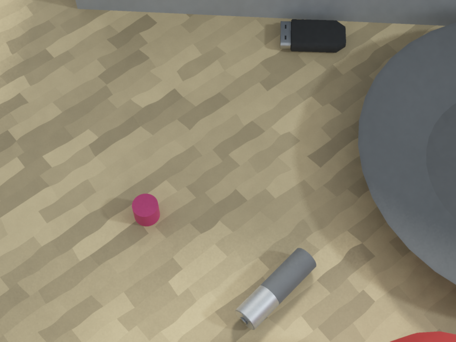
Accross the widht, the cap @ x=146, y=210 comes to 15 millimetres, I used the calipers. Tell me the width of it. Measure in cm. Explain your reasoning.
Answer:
Actual span = 1.5 cm (as stated)
Answer: 1.5 cm
